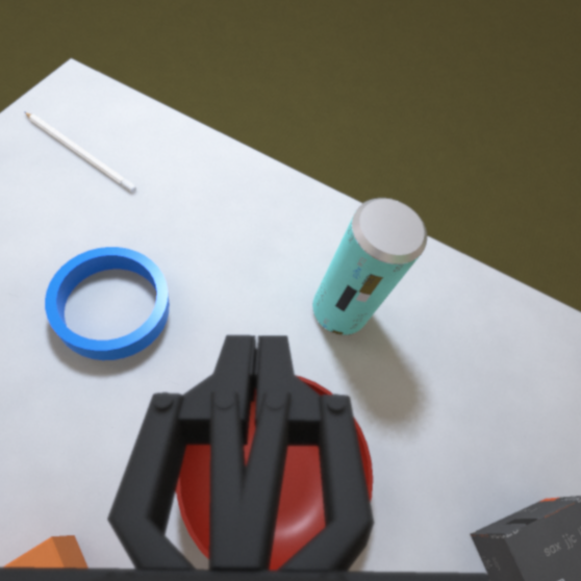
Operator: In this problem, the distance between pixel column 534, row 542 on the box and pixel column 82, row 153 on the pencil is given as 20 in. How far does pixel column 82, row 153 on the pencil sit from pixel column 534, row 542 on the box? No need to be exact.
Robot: 20 in
